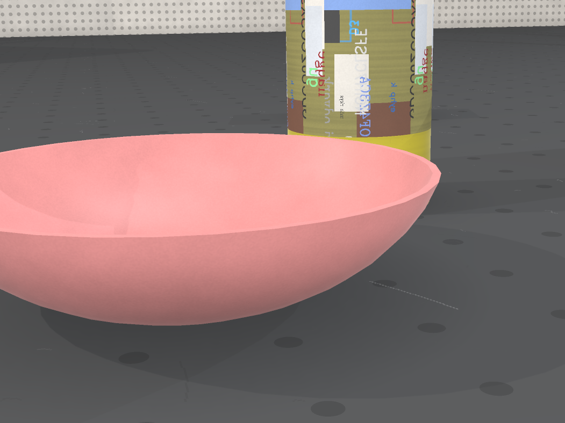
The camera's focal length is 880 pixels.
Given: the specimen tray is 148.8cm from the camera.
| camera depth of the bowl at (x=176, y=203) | 40.1cm |
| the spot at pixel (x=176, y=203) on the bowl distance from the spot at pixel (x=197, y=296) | 15.1cm |
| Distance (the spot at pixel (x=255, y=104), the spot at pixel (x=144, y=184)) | 53.1cm |
